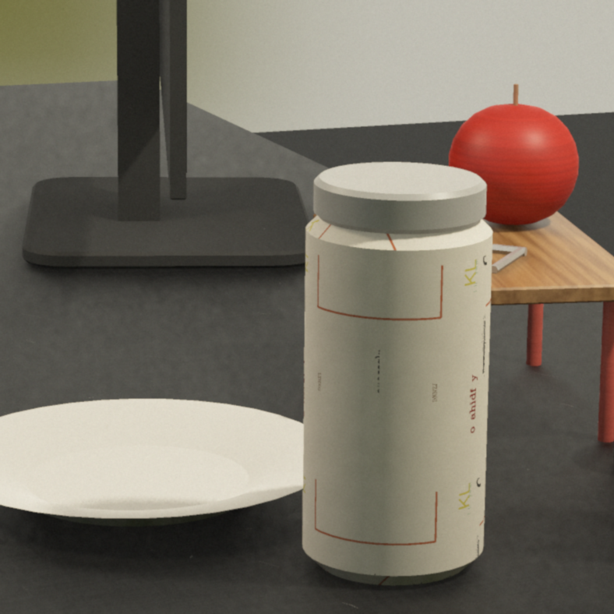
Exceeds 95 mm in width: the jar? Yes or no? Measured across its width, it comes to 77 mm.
No.
